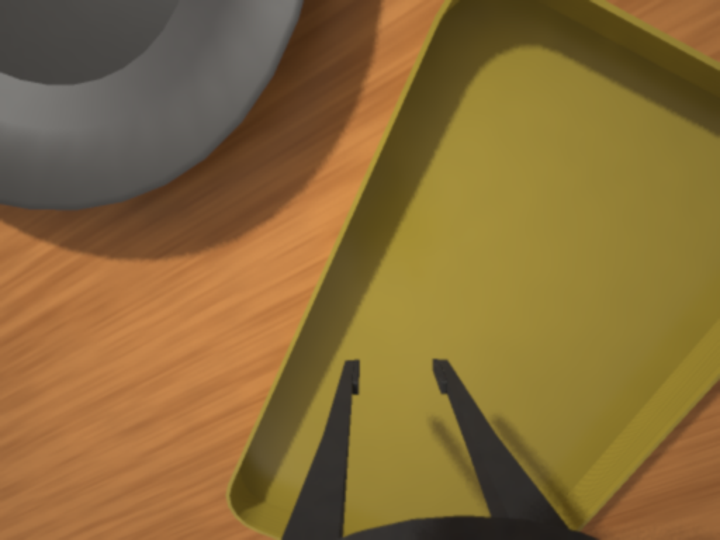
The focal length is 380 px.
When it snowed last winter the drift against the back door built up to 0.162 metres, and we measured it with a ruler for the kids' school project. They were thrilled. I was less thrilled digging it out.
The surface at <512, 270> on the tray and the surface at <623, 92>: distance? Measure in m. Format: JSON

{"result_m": 0.086}

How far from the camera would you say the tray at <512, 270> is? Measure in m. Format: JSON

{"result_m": 0.185}

